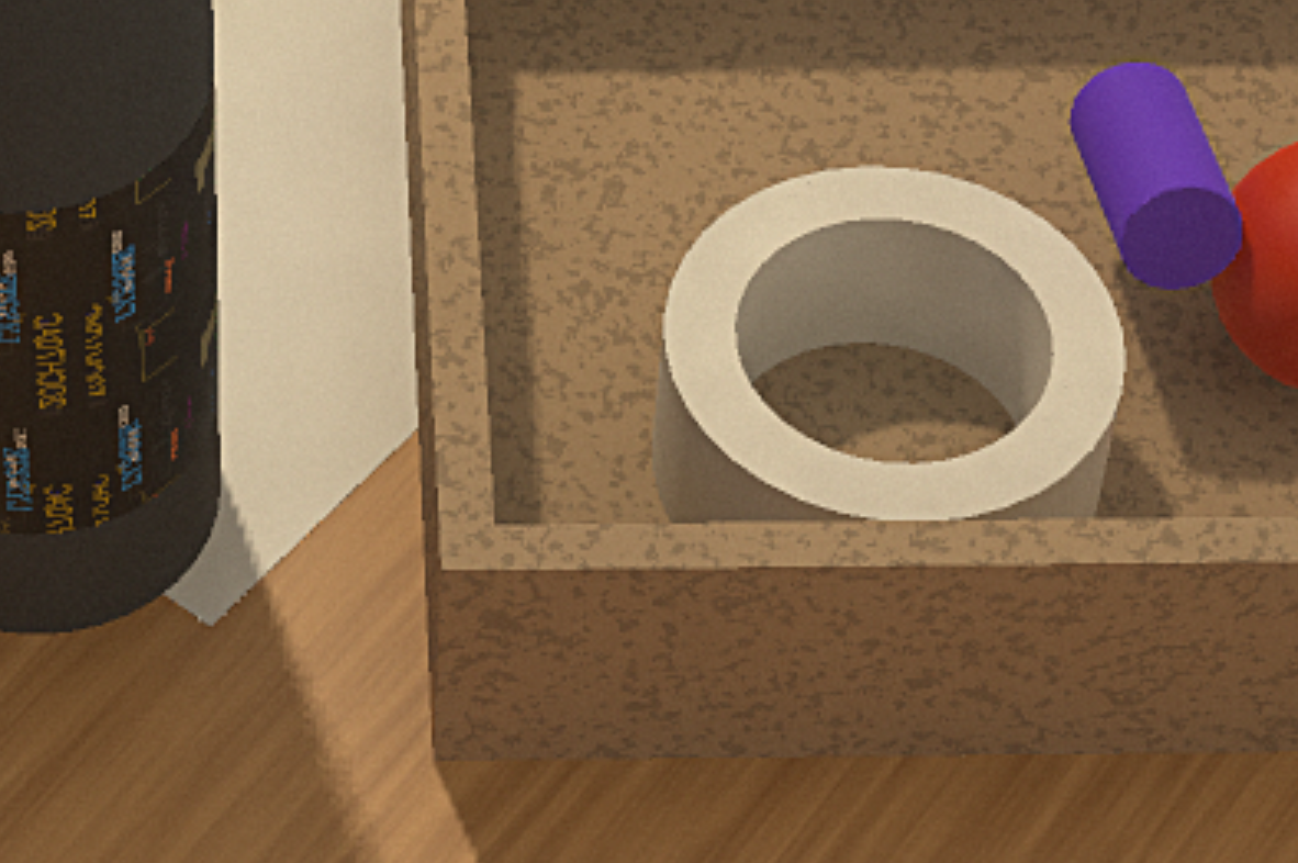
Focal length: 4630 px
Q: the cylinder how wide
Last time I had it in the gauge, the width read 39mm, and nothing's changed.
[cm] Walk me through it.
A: Physical span ≈ 3.9 cm (given)
Answer: 3.9 cm
